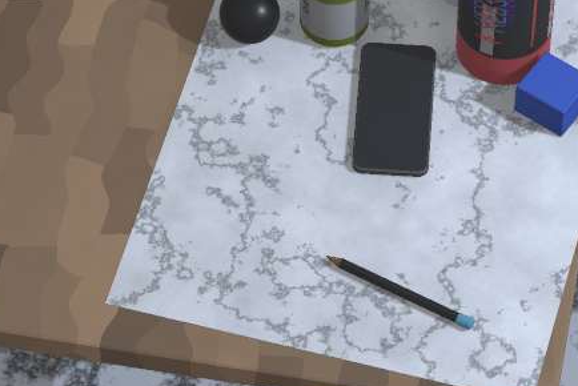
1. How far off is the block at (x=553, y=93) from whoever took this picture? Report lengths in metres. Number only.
3.36
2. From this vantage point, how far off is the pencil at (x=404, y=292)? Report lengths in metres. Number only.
3.28
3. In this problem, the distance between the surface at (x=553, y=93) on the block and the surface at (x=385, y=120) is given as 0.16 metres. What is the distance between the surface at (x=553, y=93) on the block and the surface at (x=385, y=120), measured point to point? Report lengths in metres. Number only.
0.16
